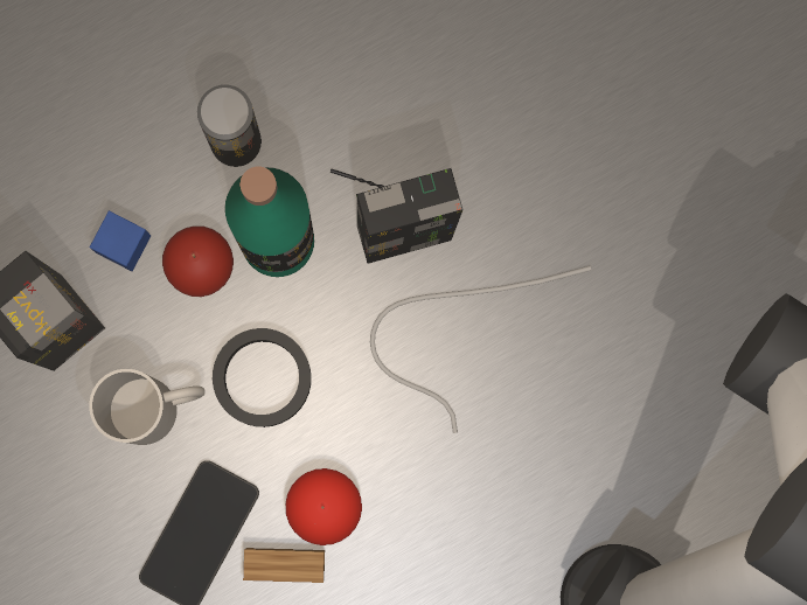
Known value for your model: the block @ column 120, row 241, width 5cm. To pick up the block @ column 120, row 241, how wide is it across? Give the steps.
True size = 5.0 cm, as given
So the width is 5.0 cm.
